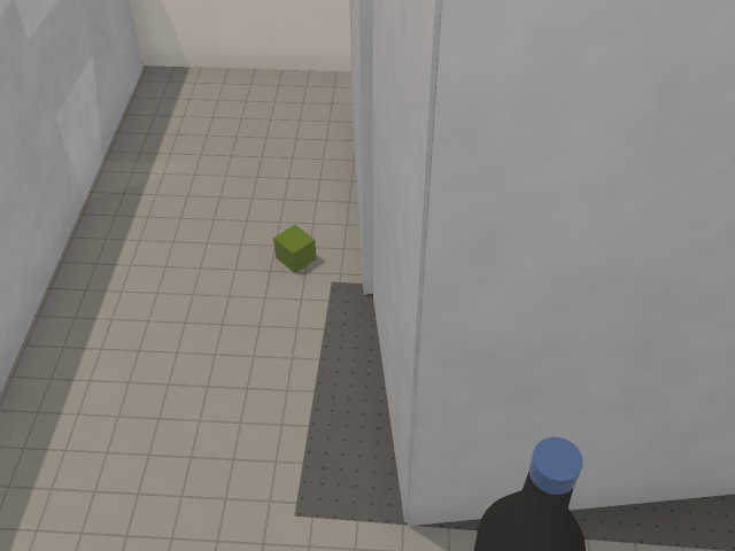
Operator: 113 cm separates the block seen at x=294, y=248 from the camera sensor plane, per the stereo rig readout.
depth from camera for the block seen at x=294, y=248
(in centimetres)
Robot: The depth is 113 cm.
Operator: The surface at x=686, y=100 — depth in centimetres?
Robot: Depth: 50.6 cm.
